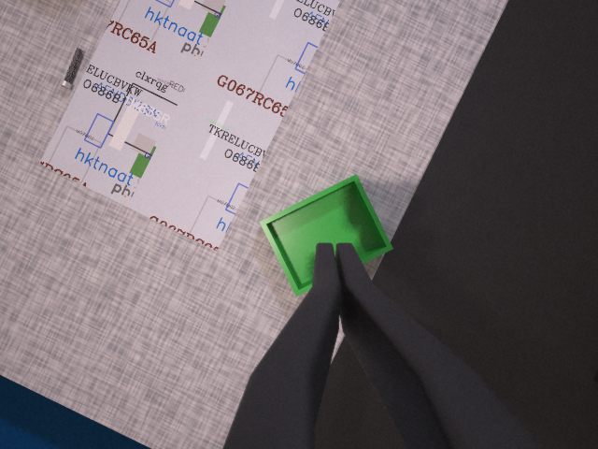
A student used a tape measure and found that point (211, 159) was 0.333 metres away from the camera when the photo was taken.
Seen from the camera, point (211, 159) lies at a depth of 0.333 metres.
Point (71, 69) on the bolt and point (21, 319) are 0.301 metres apart.
